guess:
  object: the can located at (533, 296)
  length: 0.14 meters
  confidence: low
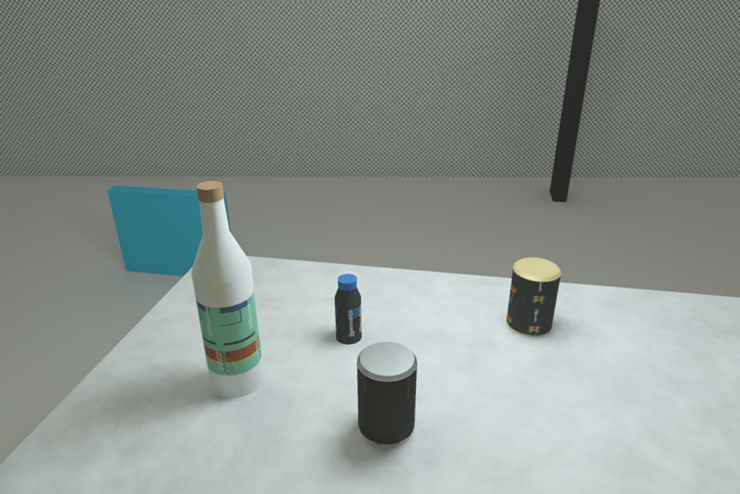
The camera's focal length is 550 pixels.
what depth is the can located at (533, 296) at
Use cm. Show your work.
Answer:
Actual size ≈ 12.6 cm
Endpoints: (528, 335), (538, 258)
Size in pixels = √((538 - 528)² + (335 - 258)²) = 78 px
Depth = focal length × actual size / size in pixels = 550 × 12.6 / 78 = 88.8 cm
